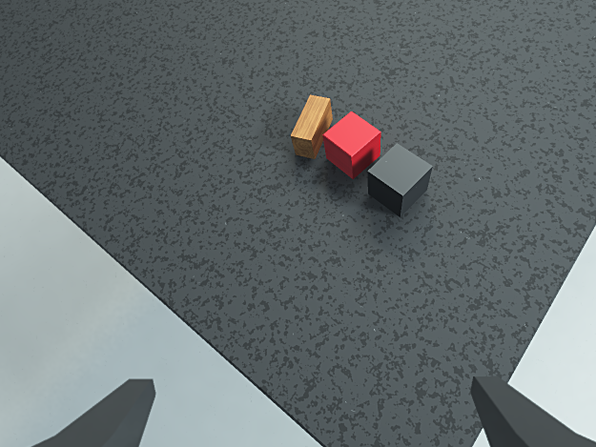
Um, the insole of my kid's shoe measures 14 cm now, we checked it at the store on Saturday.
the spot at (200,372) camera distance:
118.4 cm
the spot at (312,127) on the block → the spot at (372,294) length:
16.6 cm
